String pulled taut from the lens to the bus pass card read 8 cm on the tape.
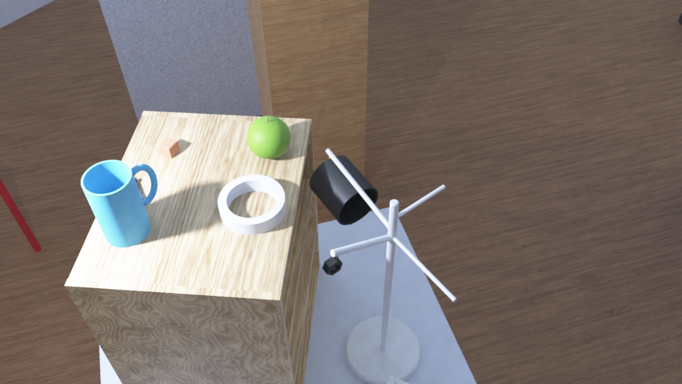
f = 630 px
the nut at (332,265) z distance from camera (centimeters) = 96
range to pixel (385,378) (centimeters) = 123
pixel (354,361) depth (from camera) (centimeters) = 125
